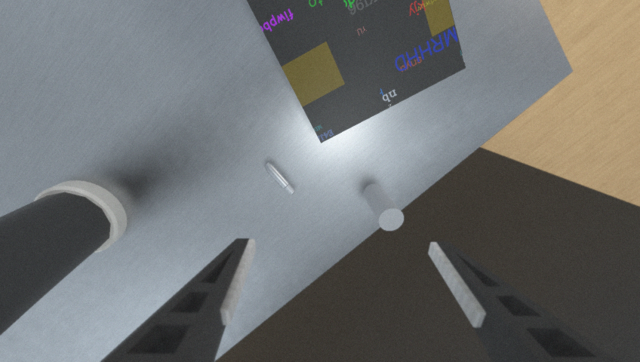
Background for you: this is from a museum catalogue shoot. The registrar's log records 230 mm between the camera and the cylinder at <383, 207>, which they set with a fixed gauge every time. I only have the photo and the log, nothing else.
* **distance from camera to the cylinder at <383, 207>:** 230 mm.
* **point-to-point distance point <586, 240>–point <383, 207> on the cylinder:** 328 mm.
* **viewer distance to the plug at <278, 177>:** 258 mm.
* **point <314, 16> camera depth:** 194 mm.
